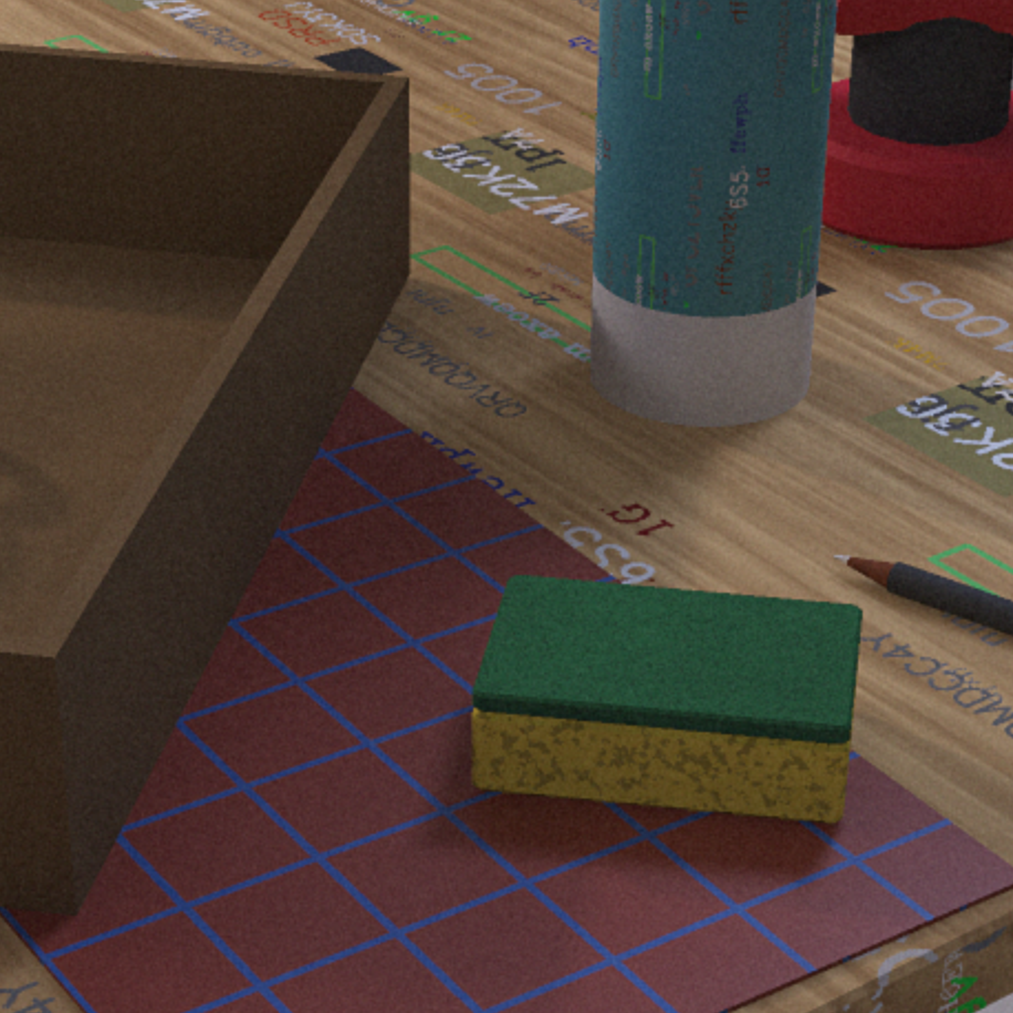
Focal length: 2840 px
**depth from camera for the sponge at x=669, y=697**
~29.1 inches.

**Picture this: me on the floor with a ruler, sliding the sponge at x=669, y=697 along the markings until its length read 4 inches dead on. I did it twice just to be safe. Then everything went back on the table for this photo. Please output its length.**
4 inches.

